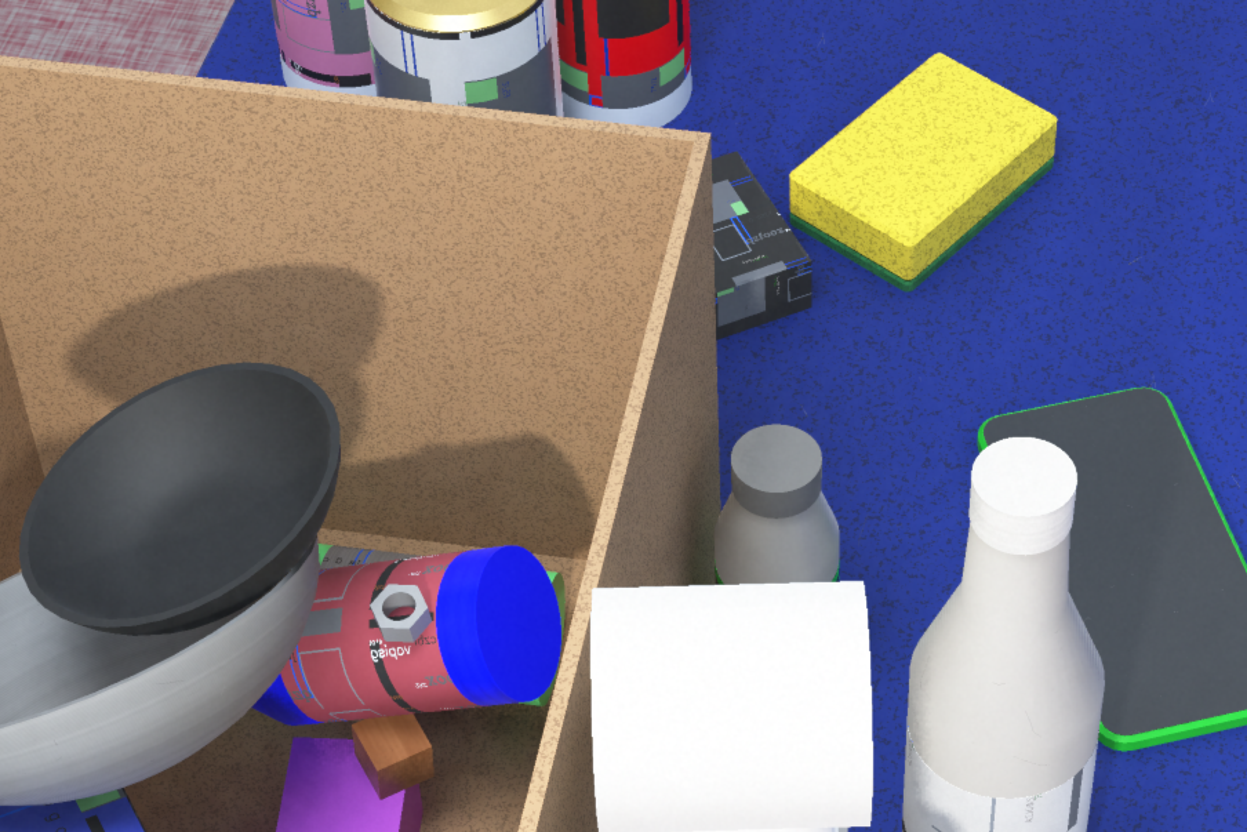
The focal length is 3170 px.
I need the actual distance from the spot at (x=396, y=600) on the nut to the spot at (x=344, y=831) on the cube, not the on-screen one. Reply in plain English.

Roughly 9.2 cm in a straight line.

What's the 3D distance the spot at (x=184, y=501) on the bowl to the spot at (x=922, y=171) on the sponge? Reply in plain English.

Just about 39.1 cm.

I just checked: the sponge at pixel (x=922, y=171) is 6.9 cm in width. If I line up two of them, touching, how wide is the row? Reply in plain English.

That comes to 13.8 cm.

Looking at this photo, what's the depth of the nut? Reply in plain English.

The camera is 99.9 cm from the nut.

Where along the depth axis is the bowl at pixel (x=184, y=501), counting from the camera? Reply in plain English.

The camera is 99.2 cm from the bowl at pixel (x=184, y=501).

